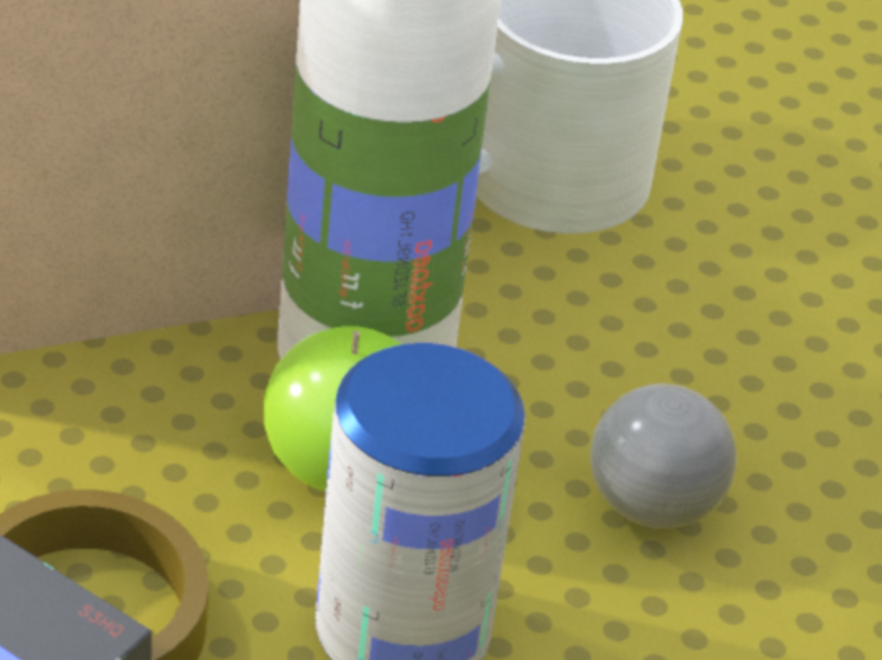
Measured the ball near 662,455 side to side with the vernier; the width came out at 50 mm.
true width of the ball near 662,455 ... 50 mm
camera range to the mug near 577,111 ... 973 mm
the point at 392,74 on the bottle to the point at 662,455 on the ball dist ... 164 mm
